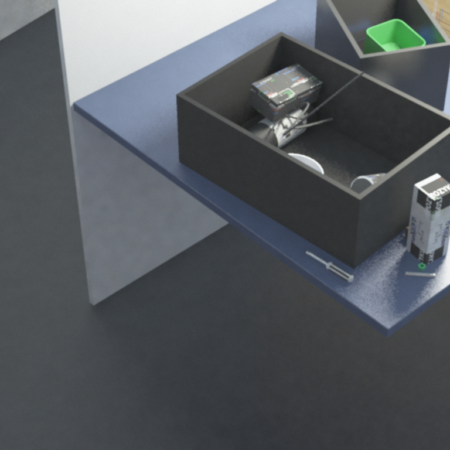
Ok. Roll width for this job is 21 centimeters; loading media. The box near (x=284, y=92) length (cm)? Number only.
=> 19
